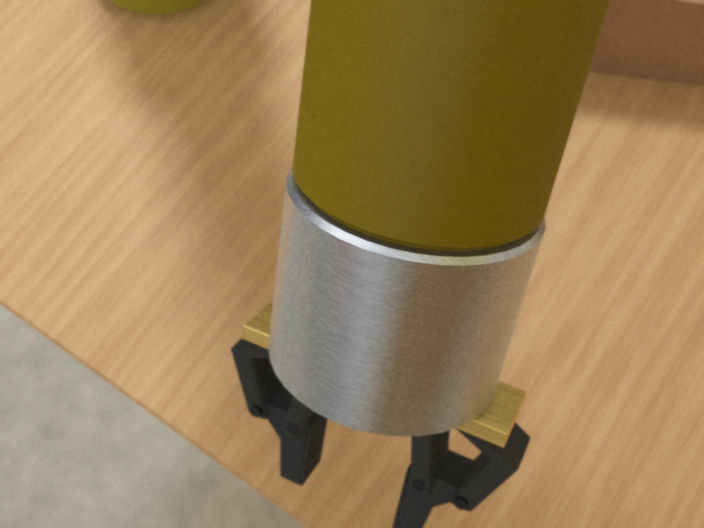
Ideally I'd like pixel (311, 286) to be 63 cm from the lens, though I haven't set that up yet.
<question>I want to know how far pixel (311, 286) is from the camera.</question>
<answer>The camera is 21.5 cm from pixel (311, 286).</answer>
